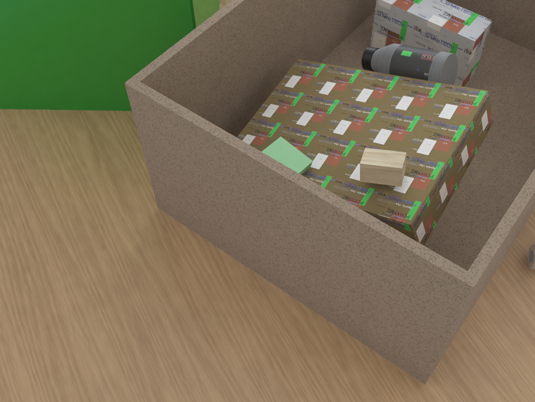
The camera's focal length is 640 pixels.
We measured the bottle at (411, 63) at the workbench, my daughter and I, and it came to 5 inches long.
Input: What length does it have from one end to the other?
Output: 5 inches end to end.
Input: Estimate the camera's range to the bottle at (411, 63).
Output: It's 31.7 inches away.
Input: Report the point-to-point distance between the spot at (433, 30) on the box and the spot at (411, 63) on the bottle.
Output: Straight line: 7.8 inches.
